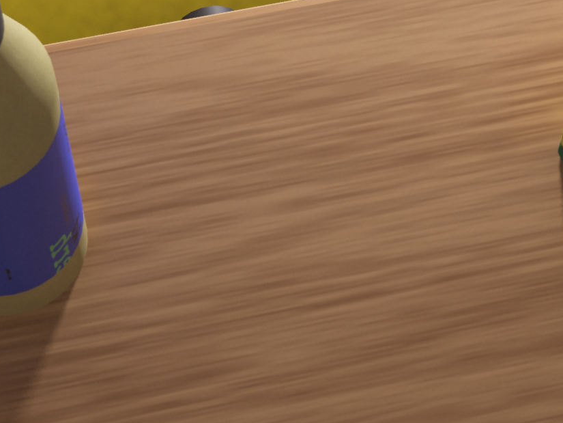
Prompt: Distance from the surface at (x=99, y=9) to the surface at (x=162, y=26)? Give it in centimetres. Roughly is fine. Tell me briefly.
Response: approx 22 cm

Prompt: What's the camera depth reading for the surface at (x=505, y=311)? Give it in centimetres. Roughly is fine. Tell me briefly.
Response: About 56 cm from the camera.

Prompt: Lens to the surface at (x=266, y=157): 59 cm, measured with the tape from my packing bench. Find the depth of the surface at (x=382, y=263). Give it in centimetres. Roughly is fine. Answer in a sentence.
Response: It's 57 cm away.

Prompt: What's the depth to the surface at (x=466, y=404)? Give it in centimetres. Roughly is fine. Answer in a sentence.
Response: The camera is 55 cm from the surface at (x=466, y=404).

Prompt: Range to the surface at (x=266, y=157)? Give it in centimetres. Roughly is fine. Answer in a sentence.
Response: I'll go with the given 59 cm.

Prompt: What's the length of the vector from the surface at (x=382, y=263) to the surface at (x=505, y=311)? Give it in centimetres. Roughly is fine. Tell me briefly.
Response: 4 cm

